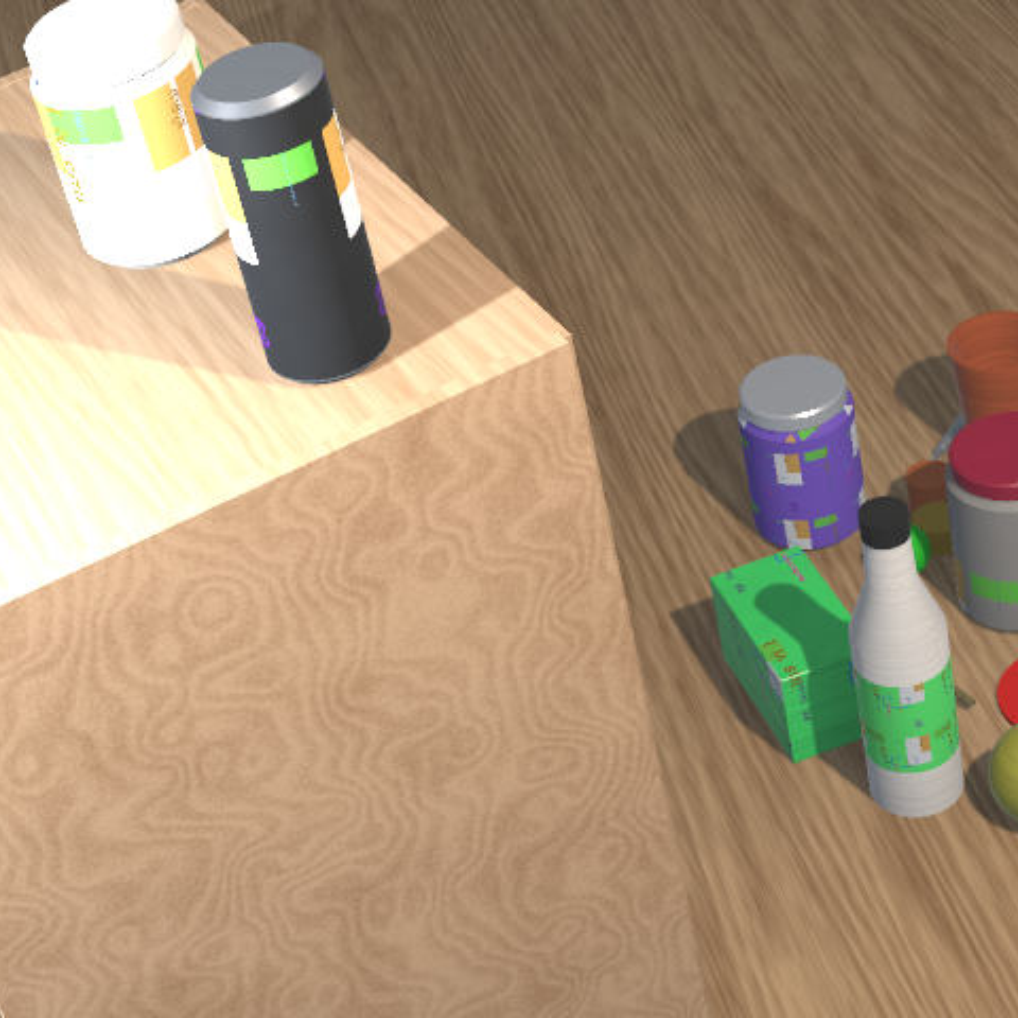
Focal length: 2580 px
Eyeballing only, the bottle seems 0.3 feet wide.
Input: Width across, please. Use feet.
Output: 0.2
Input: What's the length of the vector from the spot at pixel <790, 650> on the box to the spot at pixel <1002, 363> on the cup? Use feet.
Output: 1.1
